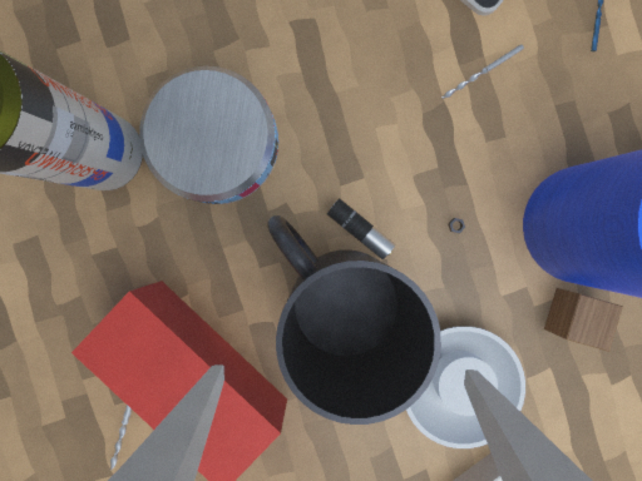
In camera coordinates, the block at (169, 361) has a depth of 263 millimetres.
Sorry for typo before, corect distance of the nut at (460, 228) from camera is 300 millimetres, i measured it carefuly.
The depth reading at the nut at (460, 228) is 300 millimetres.
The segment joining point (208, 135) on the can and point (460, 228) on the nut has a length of 173 millimetres.
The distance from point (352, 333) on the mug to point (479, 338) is 83 millimetres.
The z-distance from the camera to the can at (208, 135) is 268 millimetres.
